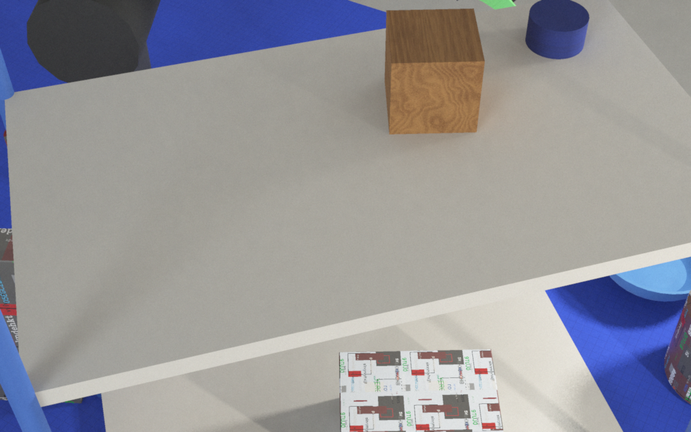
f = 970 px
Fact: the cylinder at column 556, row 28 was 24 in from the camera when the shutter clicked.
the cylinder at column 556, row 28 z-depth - 24 in
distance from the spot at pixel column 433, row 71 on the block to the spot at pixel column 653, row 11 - 80 in
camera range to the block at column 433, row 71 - 21 in
